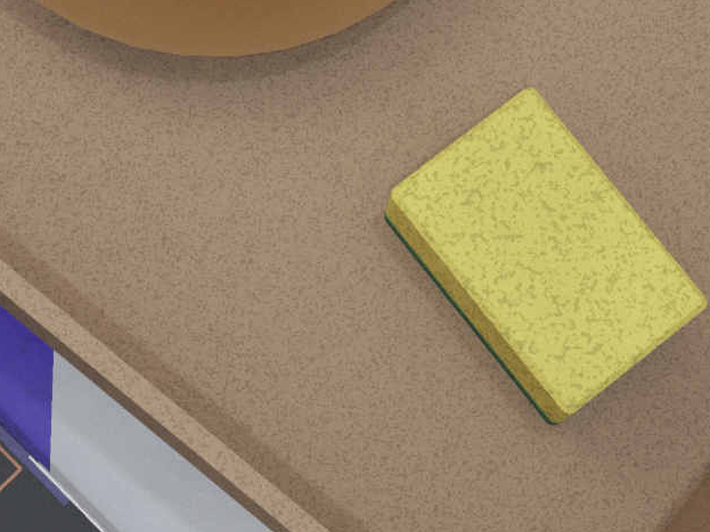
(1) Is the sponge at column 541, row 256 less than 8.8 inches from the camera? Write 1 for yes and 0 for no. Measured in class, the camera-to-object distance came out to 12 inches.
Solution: 0
